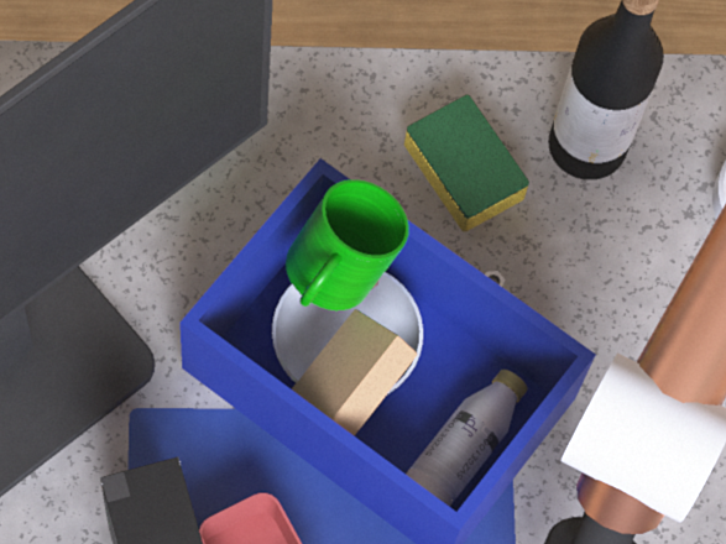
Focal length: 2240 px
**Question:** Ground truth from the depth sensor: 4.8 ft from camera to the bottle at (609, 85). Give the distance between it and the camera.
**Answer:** 4.8 ft from the camera.

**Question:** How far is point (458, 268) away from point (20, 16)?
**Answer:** It comes to 2.7 ft.

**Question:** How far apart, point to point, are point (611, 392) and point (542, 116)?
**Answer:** Straight line: 1.3 ft.

